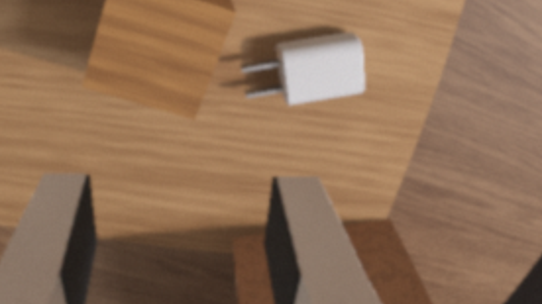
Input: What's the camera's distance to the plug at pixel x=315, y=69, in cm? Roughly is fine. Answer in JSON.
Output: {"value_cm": 22}
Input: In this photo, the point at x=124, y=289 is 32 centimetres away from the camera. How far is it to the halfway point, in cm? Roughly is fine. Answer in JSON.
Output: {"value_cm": 16}
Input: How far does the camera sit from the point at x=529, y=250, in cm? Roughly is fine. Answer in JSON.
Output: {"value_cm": 36}
